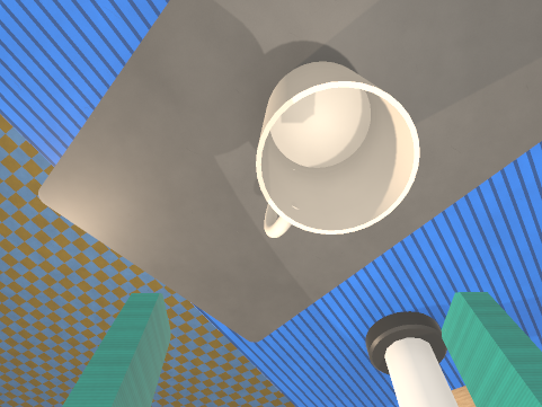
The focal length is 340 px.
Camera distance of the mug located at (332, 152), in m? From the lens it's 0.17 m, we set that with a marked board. 0.17
